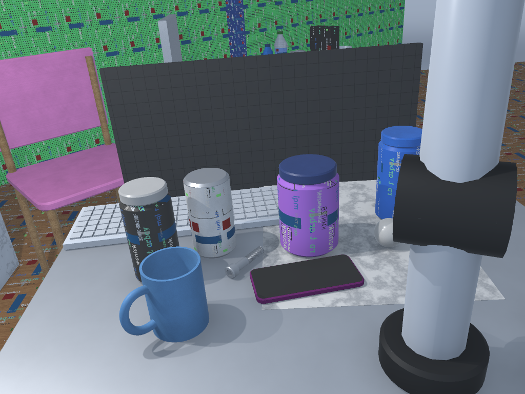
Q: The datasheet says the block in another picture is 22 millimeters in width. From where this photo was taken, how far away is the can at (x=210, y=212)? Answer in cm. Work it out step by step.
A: Physical size: about 6.3 cm
Endpoints: (189, 216), (232, 209)
Size in the image = sqrt((232 - 189)^2 + (216 - 209)^2) = 44 px
Focal length: about 440 px
Distance = focal length * physical size / size in the image = 440 * 6.3 / 44 = 63.0 cm
